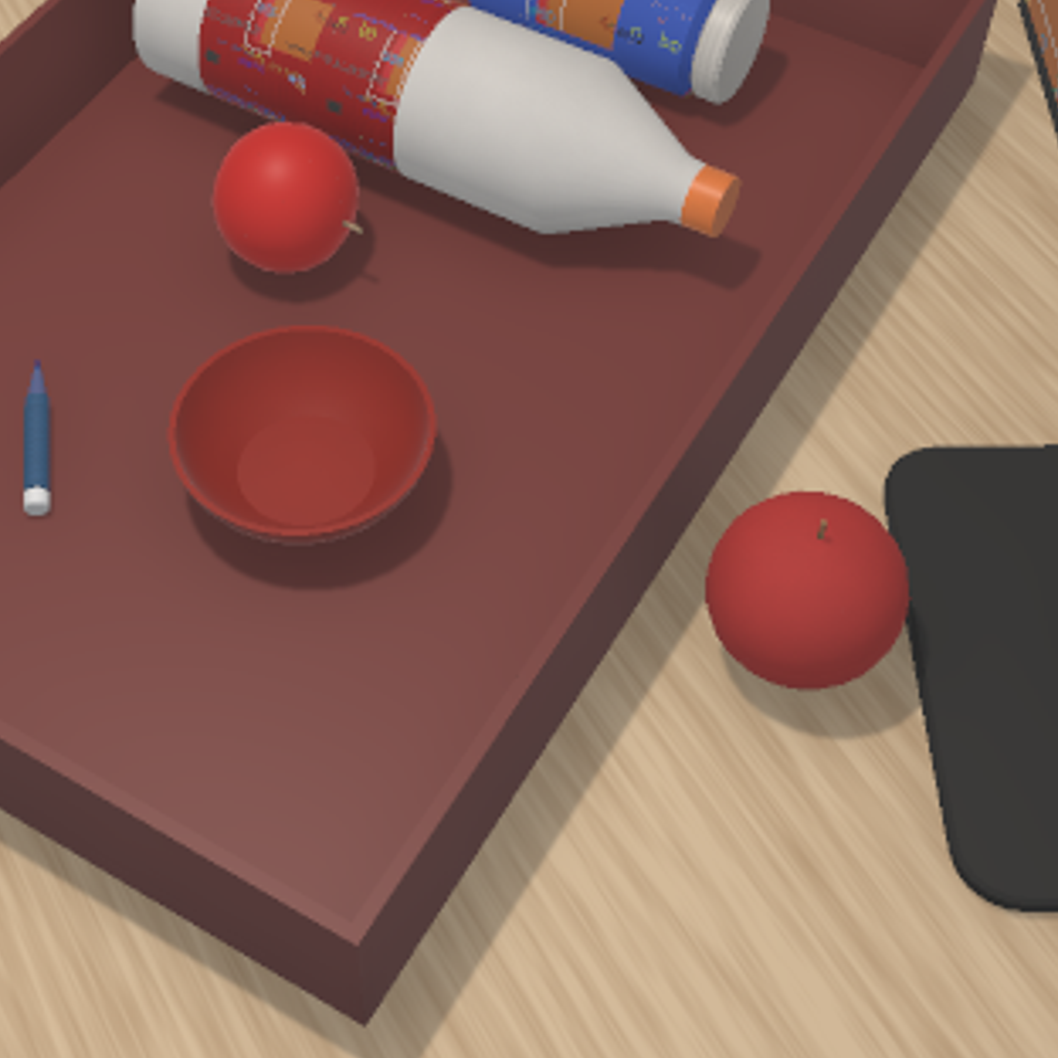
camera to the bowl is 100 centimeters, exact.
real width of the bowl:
13.2 centimeters
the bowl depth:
100 centimeters
